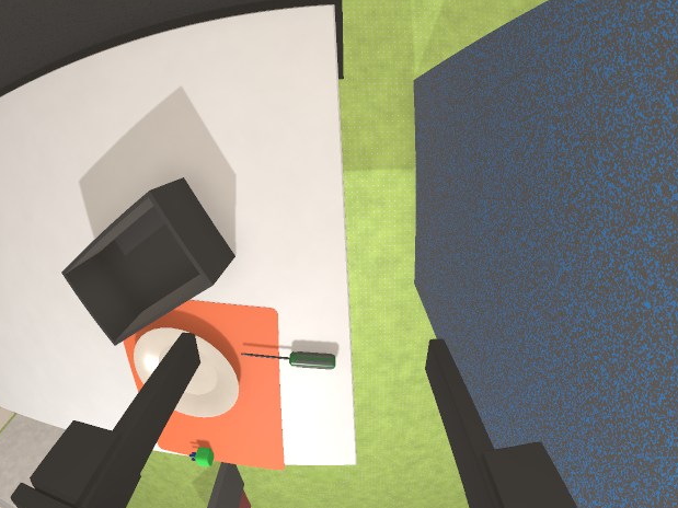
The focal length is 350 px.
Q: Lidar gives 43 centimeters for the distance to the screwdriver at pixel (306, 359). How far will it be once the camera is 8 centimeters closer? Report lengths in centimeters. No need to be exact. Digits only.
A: 35
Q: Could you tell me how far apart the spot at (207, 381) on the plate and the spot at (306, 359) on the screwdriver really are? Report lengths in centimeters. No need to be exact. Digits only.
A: 16
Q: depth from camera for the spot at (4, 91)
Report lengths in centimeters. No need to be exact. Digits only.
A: 35
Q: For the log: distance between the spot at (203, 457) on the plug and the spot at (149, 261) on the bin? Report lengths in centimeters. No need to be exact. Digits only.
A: 35
